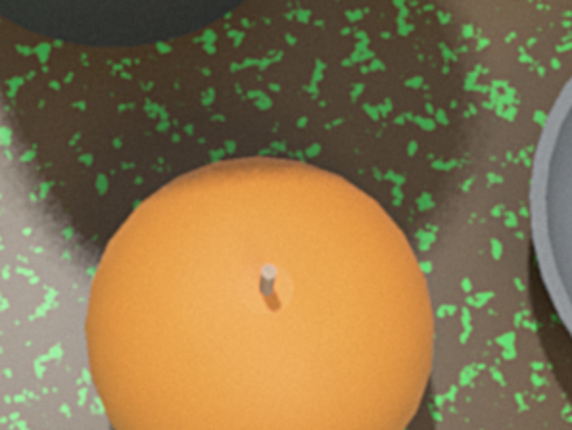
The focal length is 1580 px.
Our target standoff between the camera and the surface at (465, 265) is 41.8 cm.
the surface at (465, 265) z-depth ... 33.4 cm
